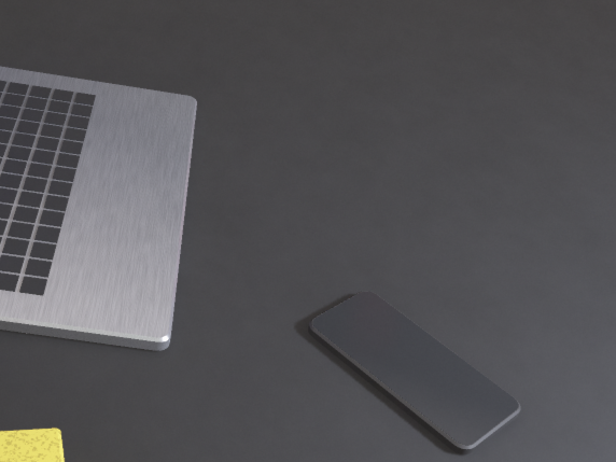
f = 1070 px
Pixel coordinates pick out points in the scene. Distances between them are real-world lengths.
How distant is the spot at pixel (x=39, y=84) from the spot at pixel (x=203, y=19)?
Approx. 0.237 m

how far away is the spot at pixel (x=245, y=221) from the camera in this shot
Approx. 0.829 m

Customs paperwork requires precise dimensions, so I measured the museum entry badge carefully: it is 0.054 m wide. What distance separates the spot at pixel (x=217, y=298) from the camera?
Approx. 0.75 m

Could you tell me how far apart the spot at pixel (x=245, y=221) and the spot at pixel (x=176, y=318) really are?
Approx. 0.13 m

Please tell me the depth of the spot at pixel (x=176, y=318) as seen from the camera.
Approx. 0.725 m

